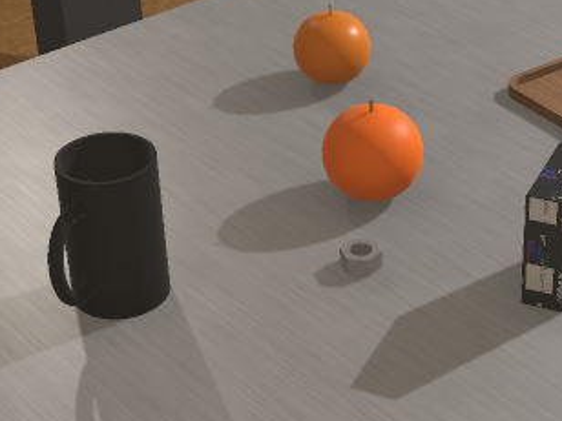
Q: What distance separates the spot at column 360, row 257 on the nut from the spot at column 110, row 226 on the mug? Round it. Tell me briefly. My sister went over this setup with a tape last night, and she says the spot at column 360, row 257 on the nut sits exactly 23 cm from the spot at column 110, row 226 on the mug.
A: Straight line: 23 cm.
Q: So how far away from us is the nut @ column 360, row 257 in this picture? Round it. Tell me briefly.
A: The camera is 139 cm from the nut @ column 360, row 257.
